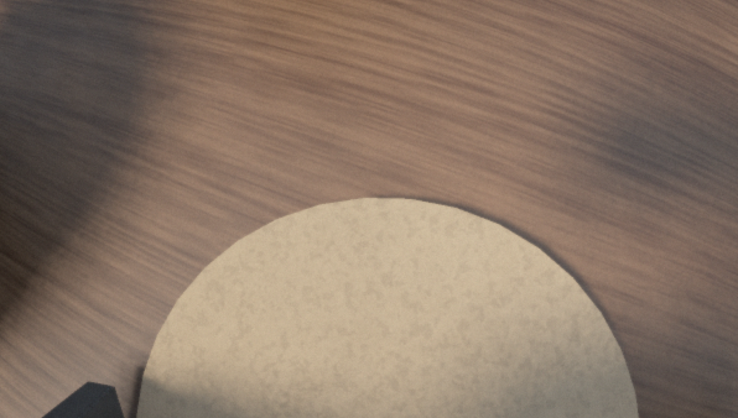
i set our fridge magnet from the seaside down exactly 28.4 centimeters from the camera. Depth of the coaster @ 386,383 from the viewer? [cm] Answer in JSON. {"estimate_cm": 7.4}
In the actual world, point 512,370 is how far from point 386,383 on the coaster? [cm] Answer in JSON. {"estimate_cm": 2}
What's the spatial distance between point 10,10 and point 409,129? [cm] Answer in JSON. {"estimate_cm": 13.1}
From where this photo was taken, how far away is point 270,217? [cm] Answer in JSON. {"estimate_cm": 8.8}
